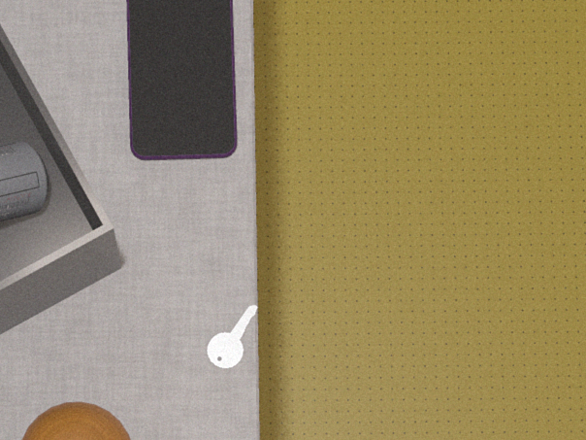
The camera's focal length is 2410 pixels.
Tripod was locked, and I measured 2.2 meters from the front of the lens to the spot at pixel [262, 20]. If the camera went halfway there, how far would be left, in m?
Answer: 1.1 meters.
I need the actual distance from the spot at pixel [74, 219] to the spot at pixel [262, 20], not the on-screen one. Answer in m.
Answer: 0.77 meters.
